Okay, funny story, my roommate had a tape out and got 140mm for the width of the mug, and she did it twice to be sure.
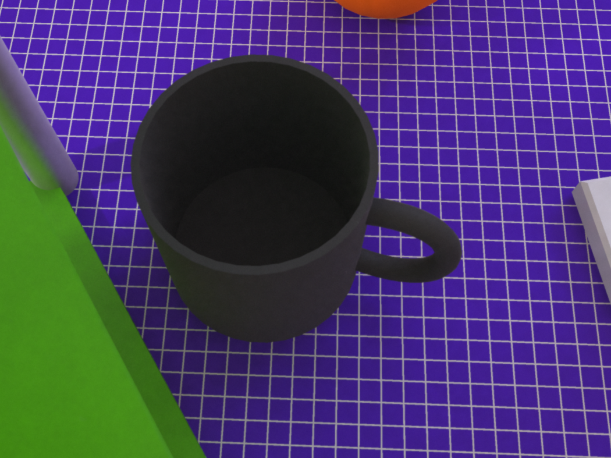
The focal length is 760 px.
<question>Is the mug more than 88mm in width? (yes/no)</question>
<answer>yes</answer>
